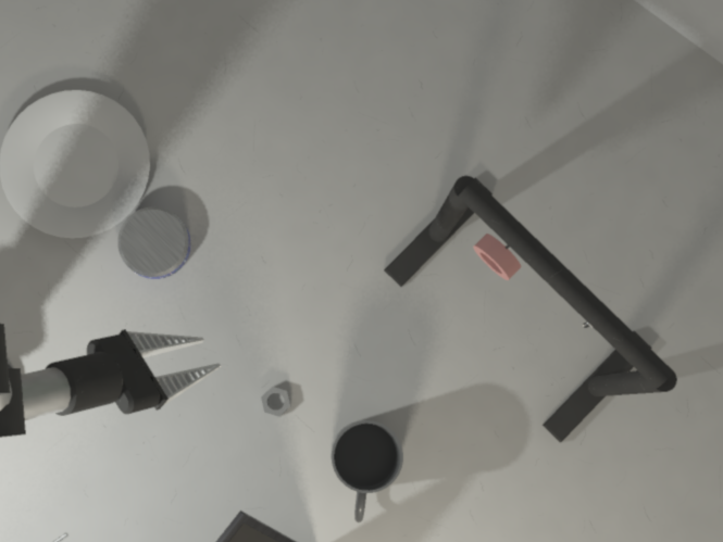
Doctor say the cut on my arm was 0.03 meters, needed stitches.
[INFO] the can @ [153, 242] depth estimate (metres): 1.63
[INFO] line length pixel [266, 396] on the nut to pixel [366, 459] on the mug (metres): 0.14
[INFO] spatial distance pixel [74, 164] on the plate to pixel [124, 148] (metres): 0.06
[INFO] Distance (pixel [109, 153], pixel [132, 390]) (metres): 0.47
